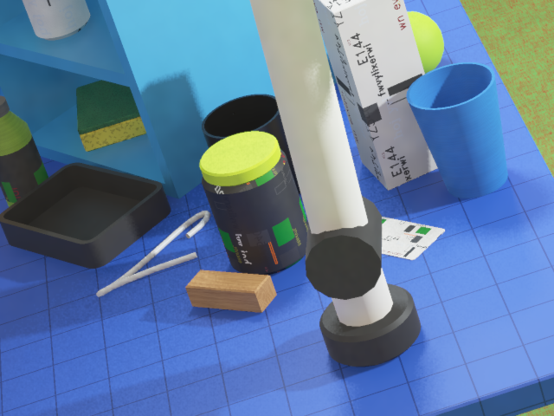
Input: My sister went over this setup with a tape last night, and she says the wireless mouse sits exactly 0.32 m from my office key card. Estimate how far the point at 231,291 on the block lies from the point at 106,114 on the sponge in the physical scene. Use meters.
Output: 0.43 m
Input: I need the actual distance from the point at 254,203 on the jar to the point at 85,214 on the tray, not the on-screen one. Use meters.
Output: 0.32 m
